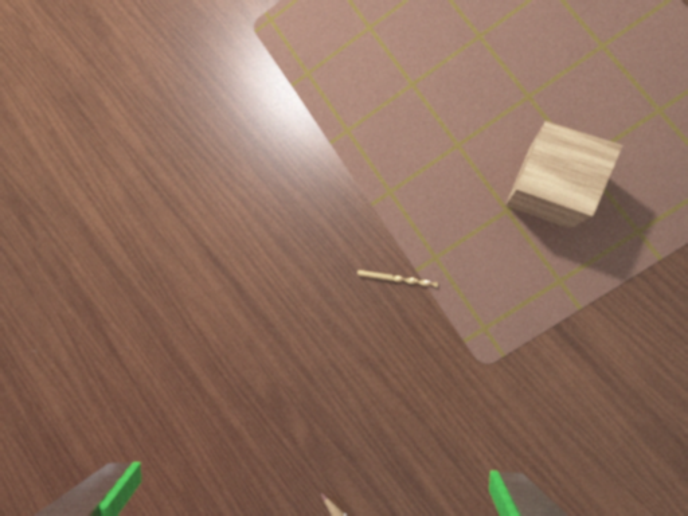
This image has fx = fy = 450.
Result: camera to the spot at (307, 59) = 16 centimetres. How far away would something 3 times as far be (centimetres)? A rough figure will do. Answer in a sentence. Going by the figure you gave, it's 48 centimetres.
